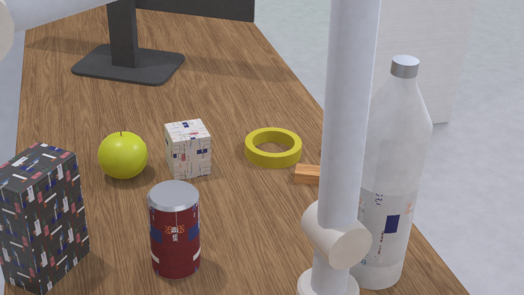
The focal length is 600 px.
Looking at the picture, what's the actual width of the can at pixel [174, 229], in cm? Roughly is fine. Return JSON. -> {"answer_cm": 6}
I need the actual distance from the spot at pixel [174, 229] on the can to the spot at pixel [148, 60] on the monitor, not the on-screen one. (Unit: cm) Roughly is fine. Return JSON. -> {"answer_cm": 71}
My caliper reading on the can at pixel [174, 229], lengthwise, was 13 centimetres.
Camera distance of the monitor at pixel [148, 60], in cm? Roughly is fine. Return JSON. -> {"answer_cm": 135}
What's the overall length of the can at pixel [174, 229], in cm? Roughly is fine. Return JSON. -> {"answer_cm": 13}
